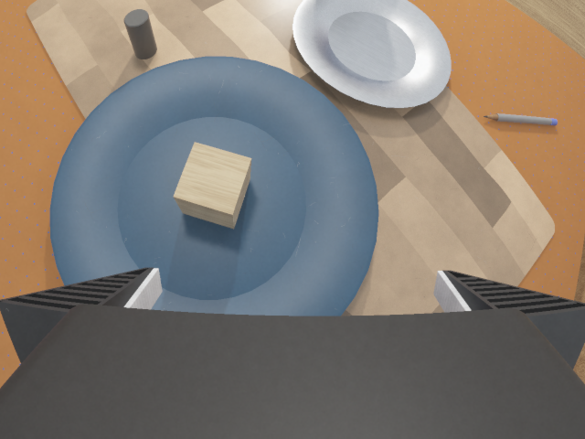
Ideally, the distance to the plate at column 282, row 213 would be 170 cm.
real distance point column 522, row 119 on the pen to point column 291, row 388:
40.8 cm
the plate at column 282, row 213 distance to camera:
28.5 cm
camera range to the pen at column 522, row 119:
34.5 cm
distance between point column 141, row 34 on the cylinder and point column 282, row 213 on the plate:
19.5 cm
